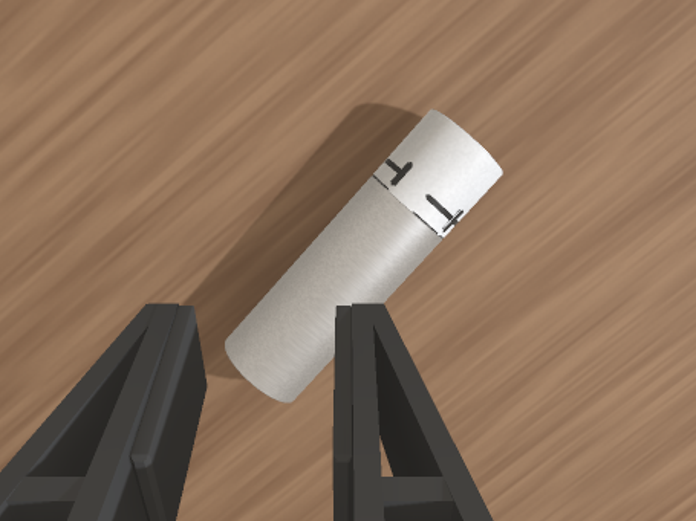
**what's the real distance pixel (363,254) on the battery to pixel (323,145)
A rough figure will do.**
It's about 3 centimeters.

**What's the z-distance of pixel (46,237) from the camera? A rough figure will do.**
15 centimeters or so.

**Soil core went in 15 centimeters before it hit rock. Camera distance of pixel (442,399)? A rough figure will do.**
About 17 centimeters.

